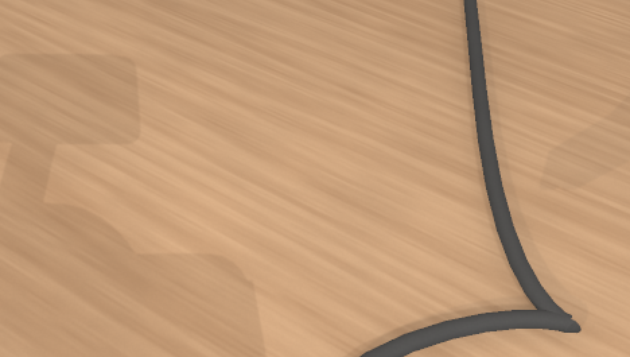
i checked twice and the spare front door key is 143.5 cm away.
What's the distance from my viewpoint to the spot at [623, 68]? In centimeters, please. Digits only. 34.7
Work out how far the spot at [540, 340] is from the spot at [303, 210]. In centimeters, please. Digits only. 9.1
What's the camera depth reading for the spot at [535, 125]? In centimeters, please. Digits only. 32
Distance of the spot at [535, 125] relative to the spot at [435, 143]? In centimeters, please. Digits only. 4.4
